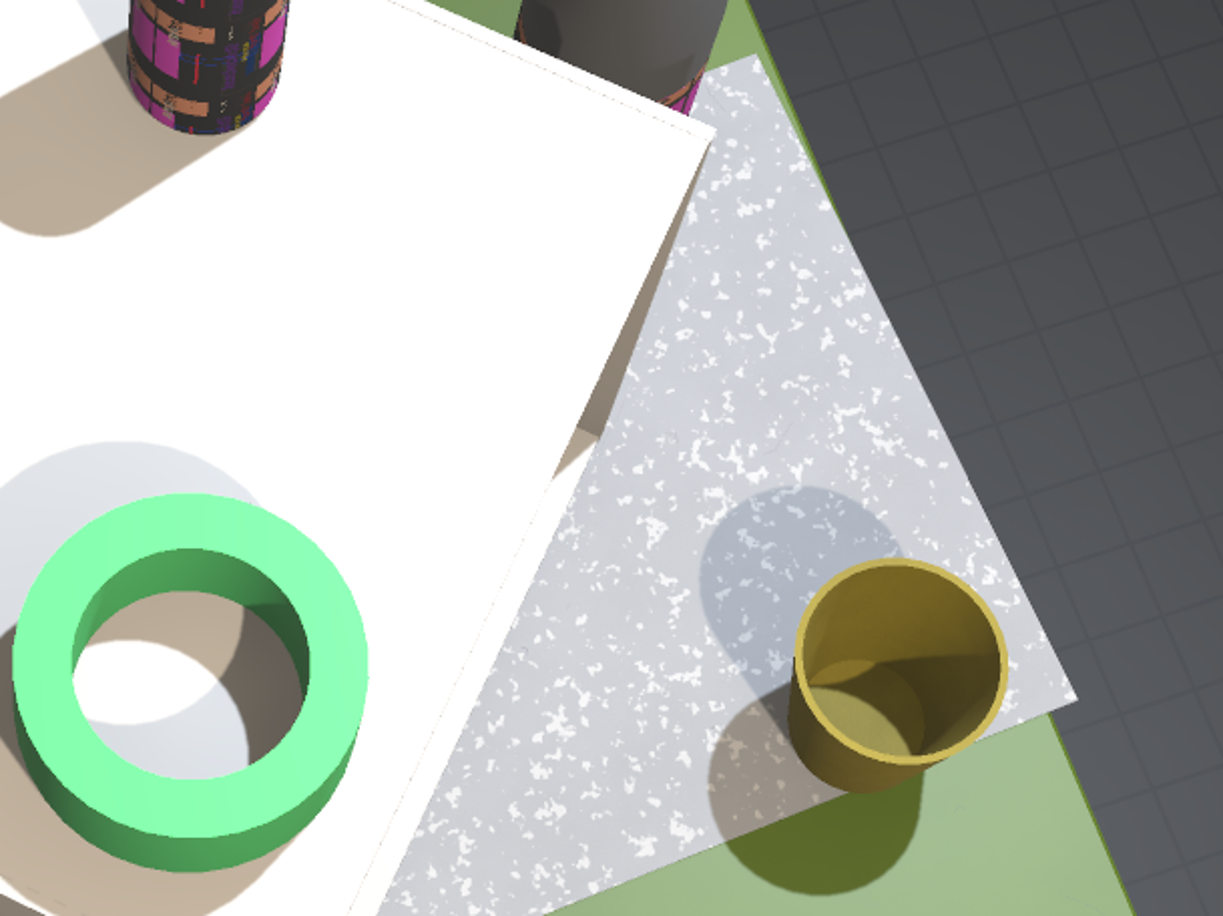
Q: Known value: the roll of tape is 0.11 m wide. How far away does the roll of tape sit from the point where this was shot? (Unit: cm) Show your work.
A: Physical size = 11.0 cm (from the question)
Edges: (13, 682), (368, 682)
Size in pixels = 368 - 13 = 355 px
Focal length ≈ 4470 px
Depth = focal length * physical size / size in pixels = 4470 * 11.0 / 355 = 138.5 cm
